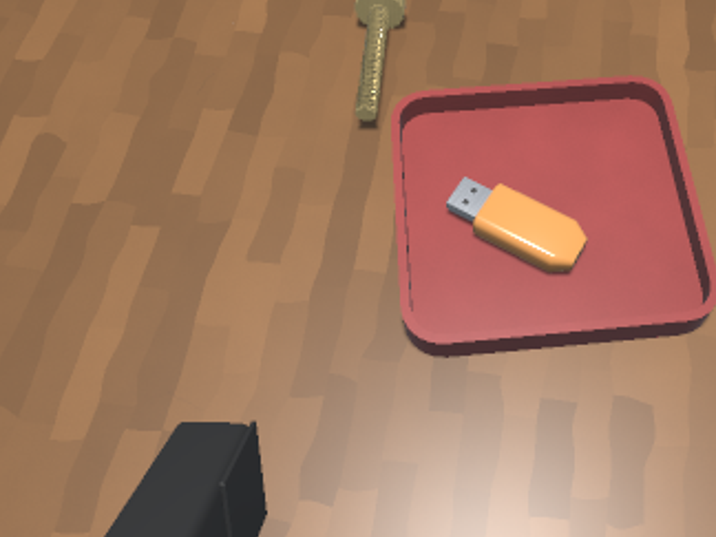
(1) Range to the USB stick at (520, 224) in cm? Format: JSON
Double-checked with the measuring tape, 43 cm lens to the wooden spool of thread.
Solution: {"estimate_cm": 24.4}
